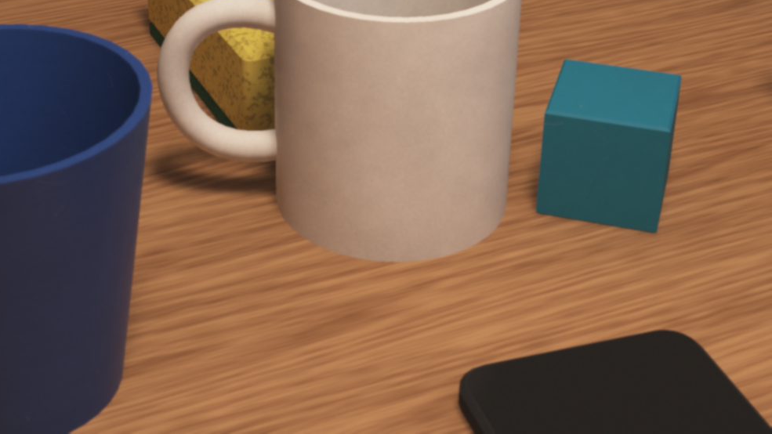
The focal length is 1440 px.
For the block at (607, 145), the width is 3.9 centimeters.
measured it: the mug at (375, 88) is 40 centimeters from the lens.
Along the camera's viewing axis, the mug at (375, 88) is 40 centimeters out.
